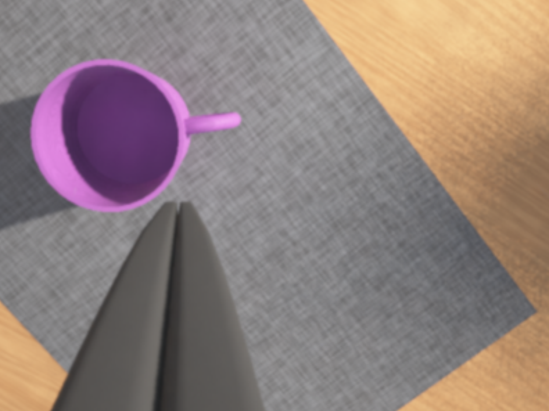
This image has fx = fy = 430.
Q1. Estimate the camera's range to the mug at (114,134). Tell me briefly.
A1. About 12.7 inches.

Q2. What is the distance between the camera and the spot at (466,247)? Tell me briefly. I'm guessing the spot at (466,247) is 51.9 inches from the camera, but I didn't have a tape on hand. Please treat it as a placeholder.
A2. Depth: 15.4 inches.

